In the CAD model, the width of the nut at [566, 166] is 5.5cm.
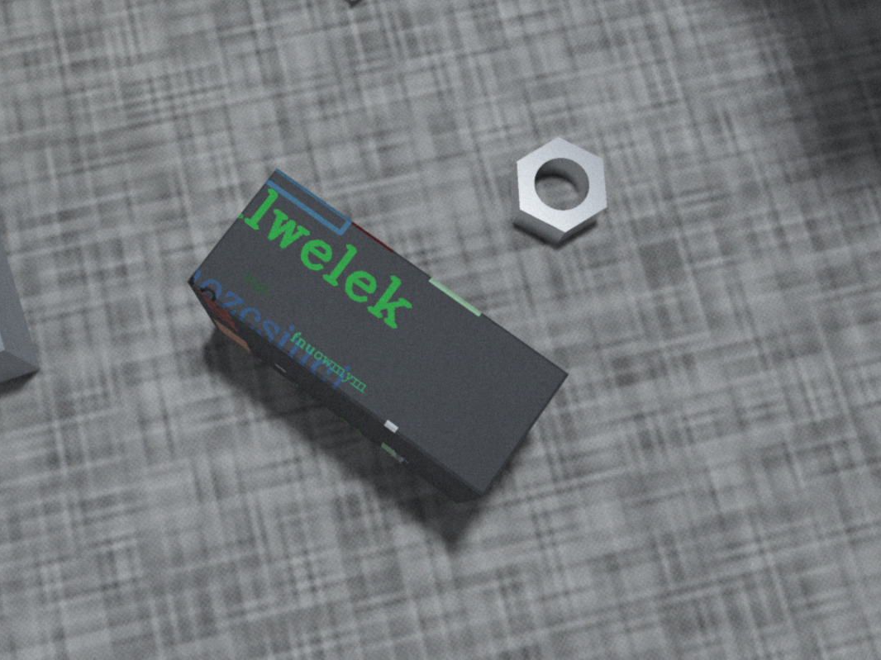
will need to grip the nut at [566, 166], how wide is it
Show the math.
Physical size: about 5.5 cm (from the question)
There's nothing to calculate: the width is 5.5 cm.
